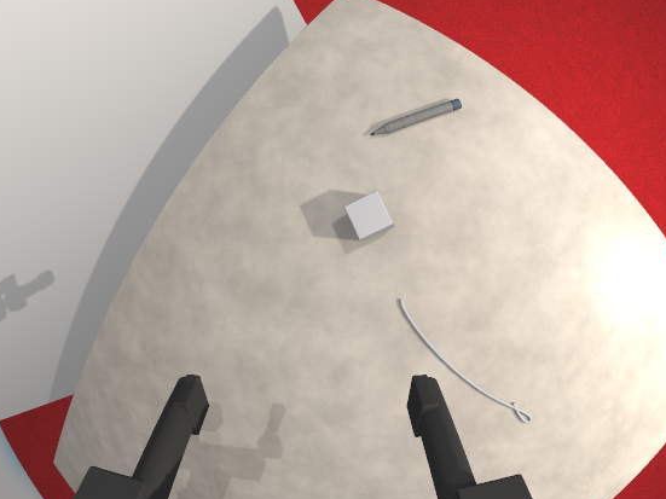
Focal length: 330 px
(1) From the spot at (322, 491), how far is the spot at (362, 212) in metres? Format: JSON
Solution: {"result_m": 0.44}
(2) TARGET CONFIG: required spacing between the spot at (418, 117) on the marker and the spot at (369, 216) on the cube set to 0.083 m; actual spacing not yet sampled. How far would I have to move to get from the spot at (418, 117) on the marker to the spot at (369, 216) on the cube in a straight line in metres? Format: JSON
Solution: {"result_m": 0.153}
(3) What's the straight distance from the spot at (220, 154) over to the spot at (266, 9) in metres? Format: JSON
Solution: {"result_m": 0.413}
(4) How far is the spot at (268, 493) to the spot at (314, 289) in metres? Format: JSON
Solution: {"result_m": 0.38}
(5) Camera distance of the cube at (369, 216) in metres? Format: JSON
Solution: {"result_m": 0.385}
